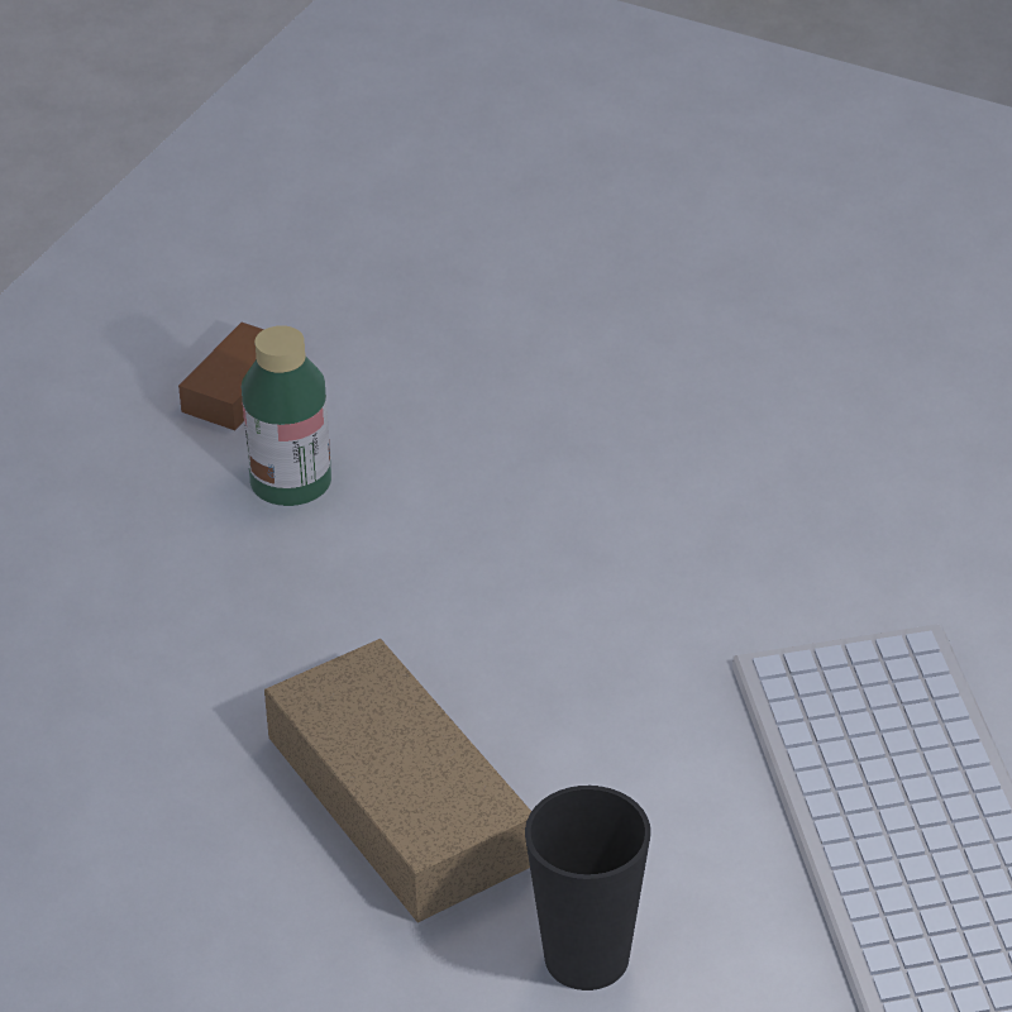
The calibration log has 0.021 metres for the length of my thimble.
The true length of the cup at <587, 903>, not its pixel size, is 0.11 metres.
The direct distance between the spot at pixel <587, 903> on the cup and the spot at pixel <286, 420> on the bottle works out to 0.44 metres.
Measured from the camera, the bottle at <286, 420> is 1.82 metres away.
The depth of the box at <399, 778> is 1.63 metres.
